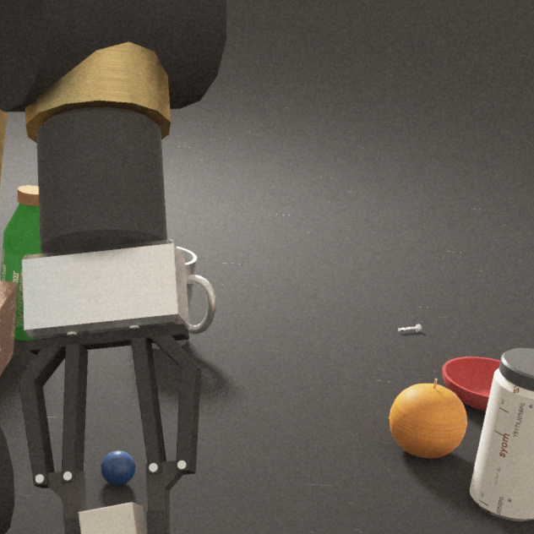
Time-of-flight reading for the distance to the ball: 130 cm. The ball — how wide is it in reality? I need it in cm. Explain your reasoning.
Depth = 130.0 cm, as given
Edge pixels: (100, 468), (134, 468)
Apparent span = 134 − 100 = 34 px
Focal length ≈ 1270 px
Real span = depth × apparent span ÷ focal length = 130.0 × 34 ÷ 1270 = 3.5 cm
